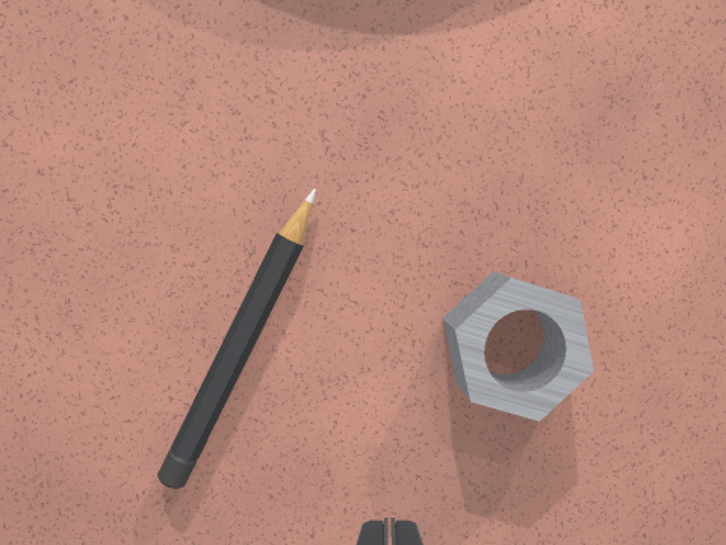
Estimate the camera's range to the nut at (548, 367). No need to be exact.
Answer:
20 cm.
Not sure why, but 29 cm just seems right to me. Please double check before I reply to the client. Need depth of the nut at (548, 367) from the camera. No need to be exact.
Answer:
20 cm.
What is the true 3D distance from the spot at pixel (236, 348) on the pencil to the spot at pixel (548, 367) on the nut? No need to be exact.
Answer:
10 cm.
